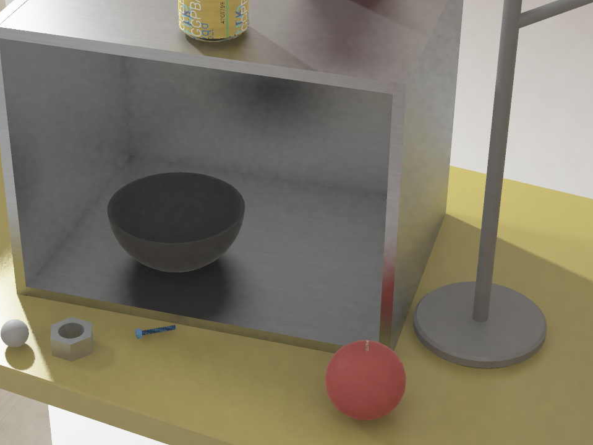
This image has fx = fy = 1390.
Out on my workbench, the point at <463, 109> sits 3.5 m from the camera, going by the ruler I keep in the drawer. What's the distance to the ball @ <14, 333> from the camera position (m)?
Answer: 1.32
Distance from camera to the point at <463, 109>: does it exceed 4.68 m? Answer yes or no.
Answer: No
